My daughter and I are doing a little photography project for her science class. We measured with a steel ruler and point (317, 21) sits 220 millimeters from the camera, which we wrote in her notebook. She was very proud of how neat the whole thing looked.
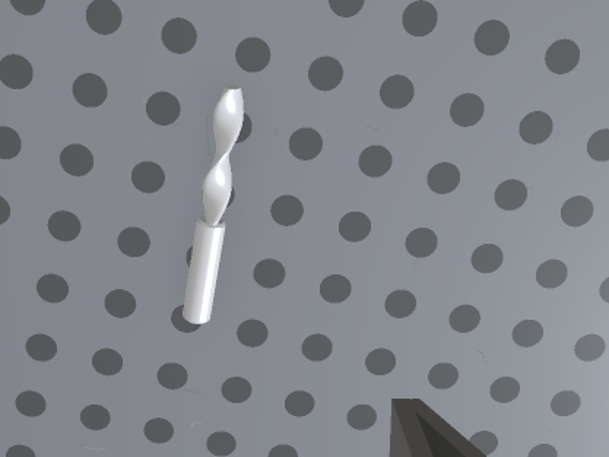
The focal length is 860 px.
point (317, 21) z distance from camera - 220 millimeters.
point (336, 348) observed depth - 254 millimeters.
